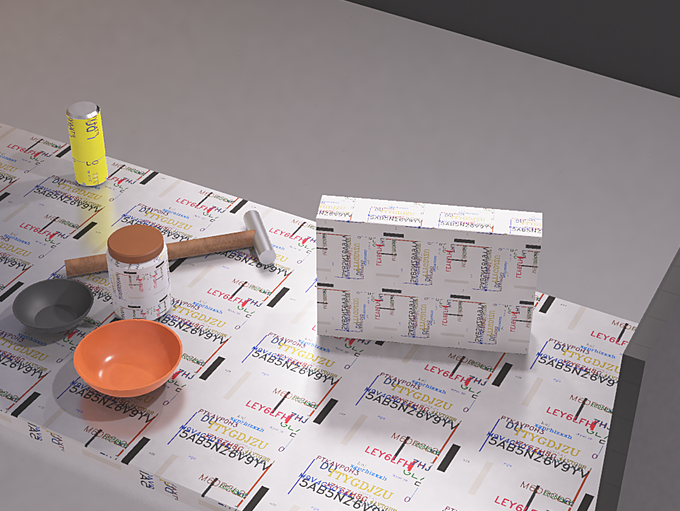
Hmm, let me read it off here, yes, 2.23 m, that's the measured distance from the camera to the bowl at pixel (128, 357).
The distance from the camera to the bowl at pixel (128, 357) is 2.23 m.
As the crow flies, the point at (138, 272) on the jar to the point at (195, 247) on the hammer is 0.24 m.
